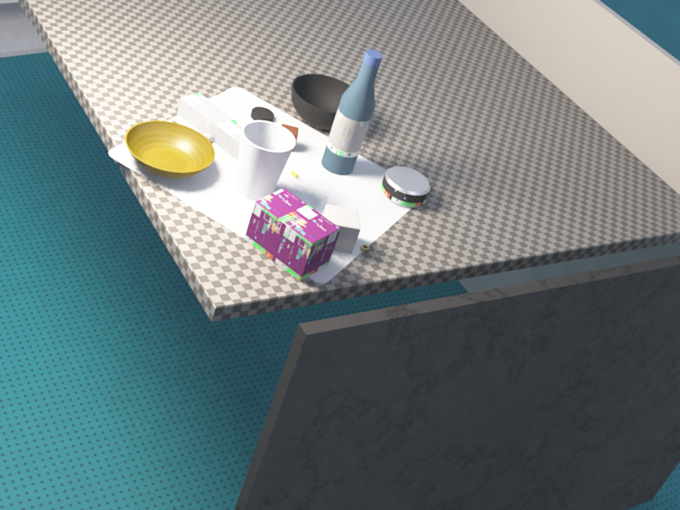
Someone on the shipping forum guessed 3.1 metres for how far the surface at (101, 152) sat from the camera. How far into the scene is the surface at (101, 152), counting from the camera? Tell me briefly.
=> 2.78 metres, roughly.
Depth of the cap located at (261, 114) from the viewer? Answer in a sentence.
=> It's roughly 1.89 metres from the lens.
